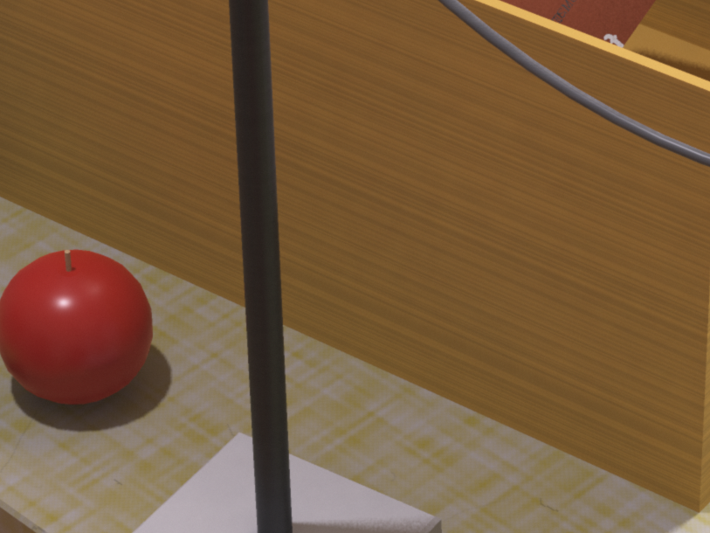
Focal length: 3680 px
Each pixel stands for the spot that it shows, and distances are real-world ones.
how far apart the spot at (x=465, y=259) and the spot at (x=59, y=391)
0.6 feet
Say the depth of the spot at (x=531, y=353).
5.2 feet
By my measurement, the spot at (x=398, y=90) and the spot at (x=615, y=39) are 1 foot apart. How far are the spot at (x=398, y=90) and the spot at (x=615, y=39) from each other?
1 foot
